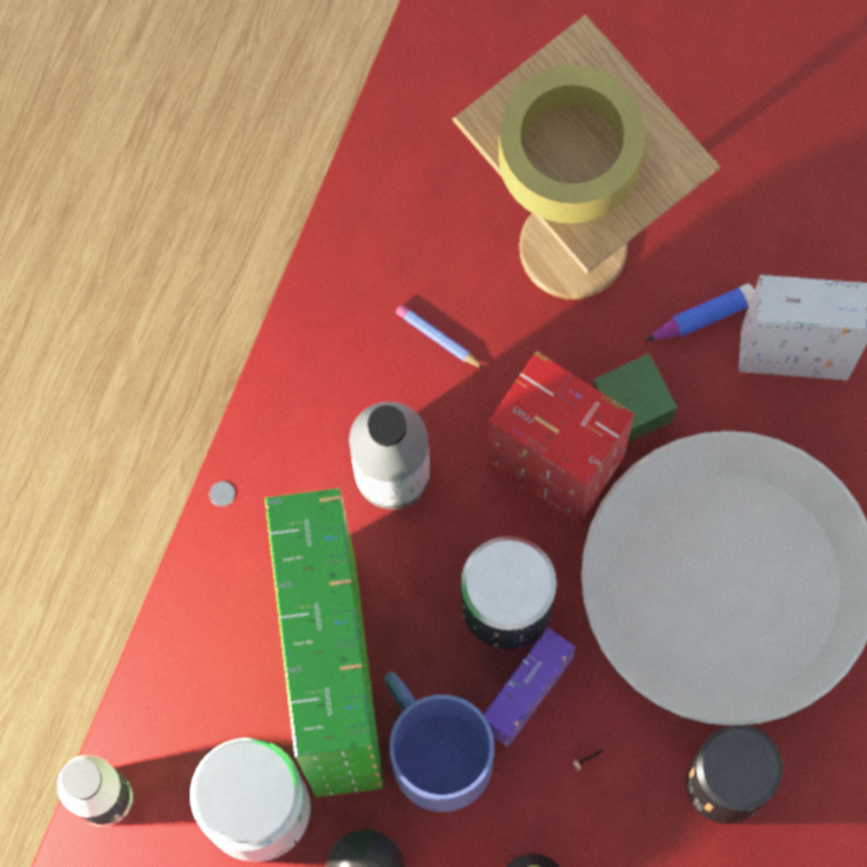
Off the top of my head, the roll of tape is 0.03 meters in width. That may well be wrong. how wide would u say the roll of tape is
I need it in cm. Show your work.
Distance ~ 210.8 cm
Edge pixels: (500, 144), (644, 144)
Span in pixels = 644 - 500 = 144 px
Focal length ~ 2890 px
True span = distance * span in pixels / focal length = 210.8 * 144 / 2890 = 10.5 cm
